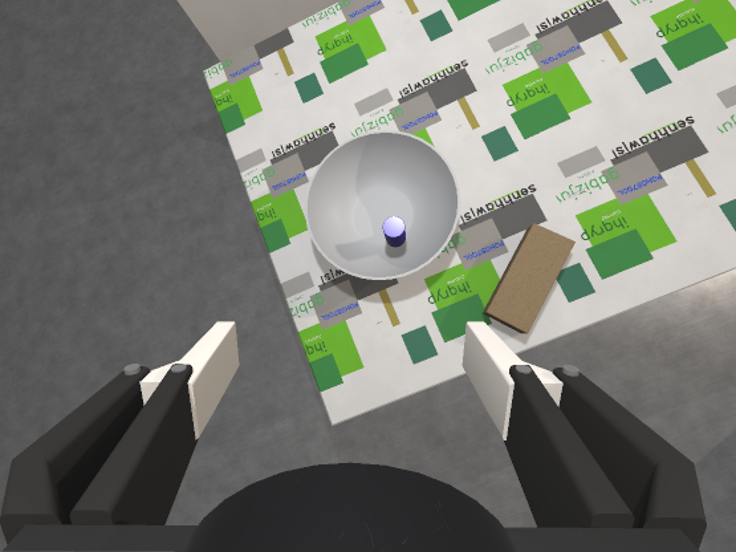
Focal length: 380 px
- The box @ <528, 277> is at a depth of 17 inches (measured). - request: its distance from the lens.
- 17 inches
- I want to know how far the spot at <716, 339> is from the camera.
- approx. 42.6 inches
